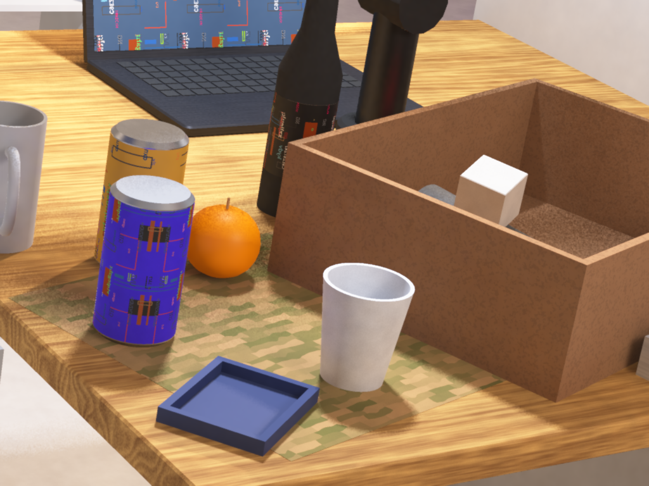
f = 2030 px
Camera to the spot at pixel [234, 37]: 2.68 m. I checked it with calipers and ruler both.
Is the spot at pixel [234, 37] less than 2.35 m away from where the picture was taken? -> no
